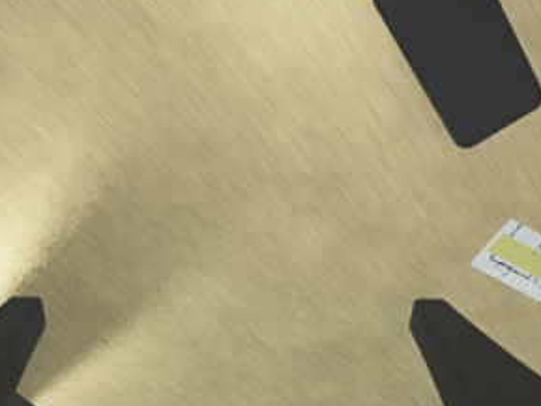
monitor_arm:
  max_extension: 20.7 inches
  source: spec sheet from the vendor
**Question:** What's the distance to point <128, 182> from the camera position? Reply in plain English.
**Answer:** Estimated at 15.4 inches.

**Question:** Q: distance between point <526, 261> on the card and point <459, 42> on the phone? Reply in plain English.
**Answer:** My estimate is 8.5 inches.

